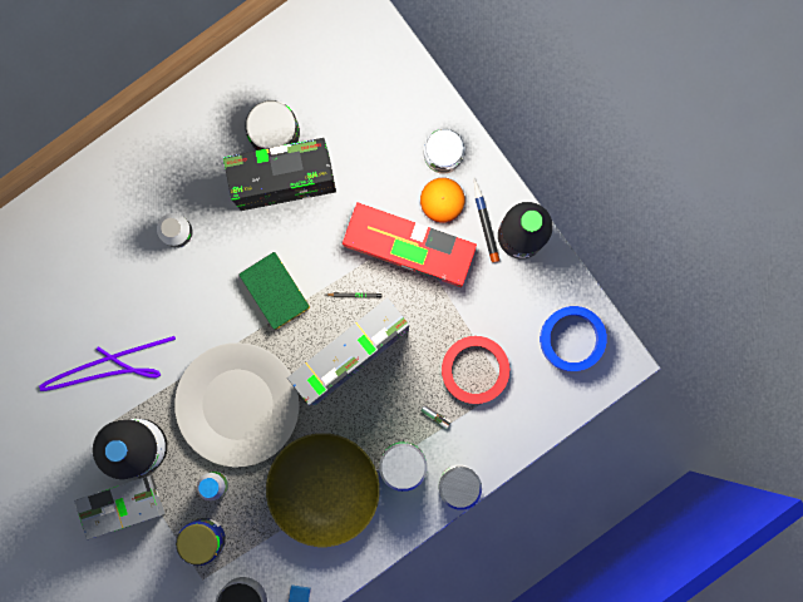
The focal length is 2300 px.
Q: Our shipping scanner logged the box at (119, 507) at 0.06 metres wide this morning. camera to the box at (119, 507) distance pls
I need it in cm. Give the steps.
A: Real size = 6.0 cm (from the question)
Opposite edges: (113, 488), (125, 525)
Apparent size = sqrt((125 - 113)**2 + (525 - 488)**2) = 39 px
Distance from the camera = focal length * real size / apparent size = 2300 * 6.0 / 39 = 353.8 cm
